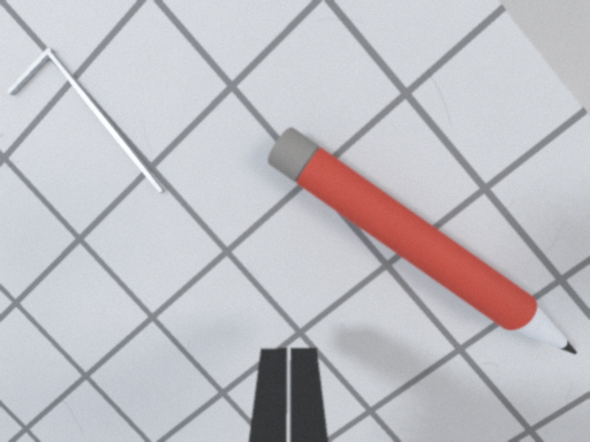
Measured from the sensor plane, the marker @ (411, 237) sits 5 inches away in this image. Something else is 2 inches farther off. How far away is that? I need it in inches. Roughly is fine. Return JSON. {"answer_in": 7}
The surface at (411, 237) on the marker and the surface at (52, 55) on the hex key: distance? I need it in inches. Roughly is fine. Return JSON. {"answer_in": 7}
